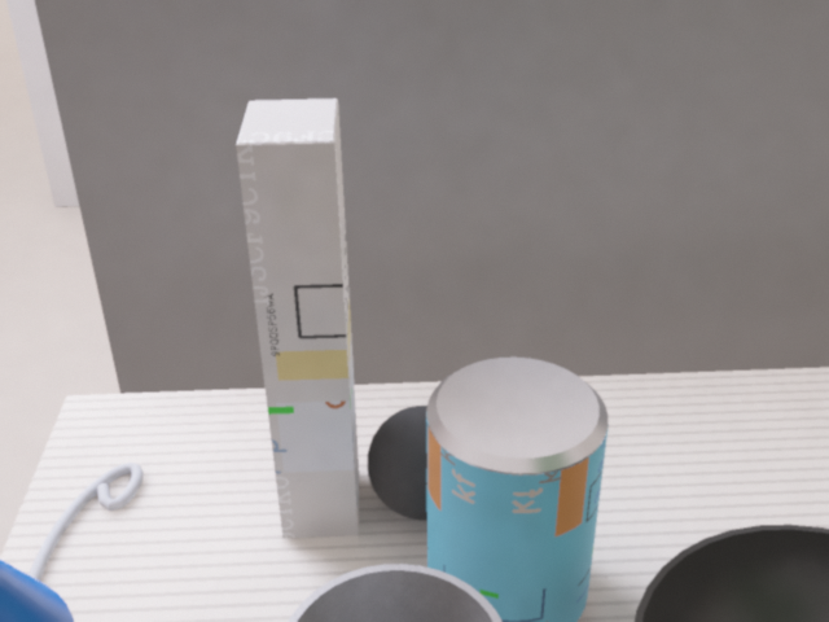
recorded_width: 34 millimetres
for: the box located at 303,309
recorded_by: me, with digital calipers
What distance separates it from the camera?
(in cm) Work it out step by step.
Real size ≈ 3.4 cm (given)
Opposite edges: (256, 321), (348, 315)
Size in pixels = √((348 - 256)² + (321 - 315)²) = 92 px
Focal length ≈ 980 px
Depth = focal length × real size / size in pixels = 980 × 3.4 / 92 = 36.2 cm
